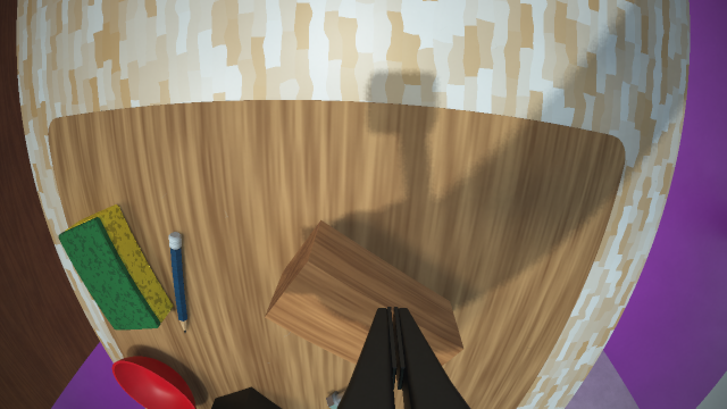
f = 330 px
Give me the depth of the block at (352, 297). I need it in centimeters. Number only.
16

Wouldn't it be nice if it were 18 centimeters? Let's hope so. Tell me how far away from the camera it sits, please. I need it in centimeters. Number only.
16

